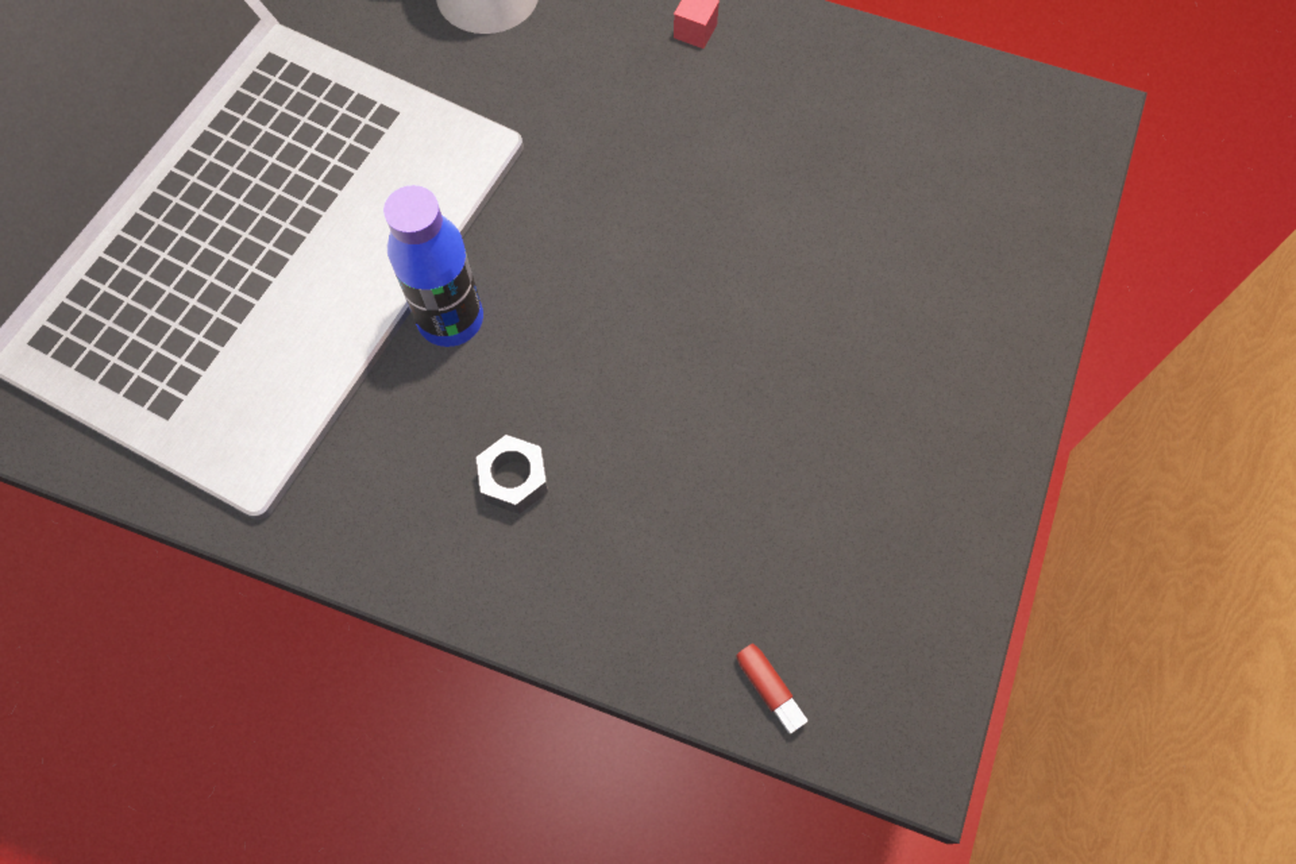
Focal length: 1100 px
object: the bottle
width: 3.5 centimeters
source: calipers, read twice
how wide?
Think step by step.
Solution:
Actual size = 3.5 cm (your figure)
There's nothing to calculate: the width is 3.5 cm.
